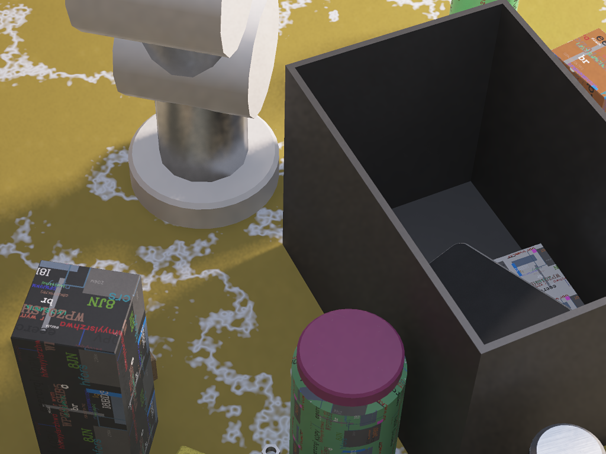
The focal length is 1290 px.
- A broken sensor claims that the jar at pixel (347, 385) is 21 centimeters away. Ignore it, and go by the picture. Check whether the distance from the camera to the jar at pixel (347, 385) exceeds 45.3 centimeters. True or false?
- true
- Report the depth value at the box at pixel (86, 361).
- approximately 86.9 centimeters
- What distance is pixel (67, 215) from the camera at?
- approximately 118.9 centimeters
